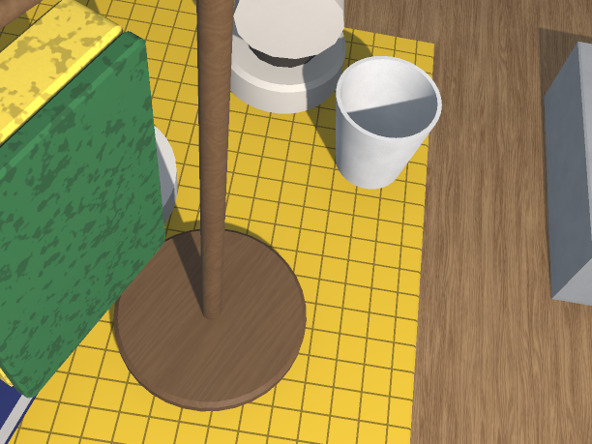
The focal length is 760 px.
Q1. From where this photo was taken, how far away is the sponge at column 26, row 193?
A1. 178 millimeters.

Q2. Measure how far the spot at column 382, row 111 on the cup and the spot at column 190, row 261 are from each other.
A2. 187 millimeters.

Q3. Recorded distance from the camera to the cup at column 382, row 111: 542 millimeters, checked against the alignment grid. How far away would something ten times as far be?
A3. 5420 millimeters.

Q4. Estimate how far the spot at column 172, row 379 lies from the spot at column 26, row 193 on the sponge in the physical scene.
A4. 301 millimeters.

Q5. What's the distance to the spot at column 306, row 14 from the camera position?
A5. 483 millimeters.

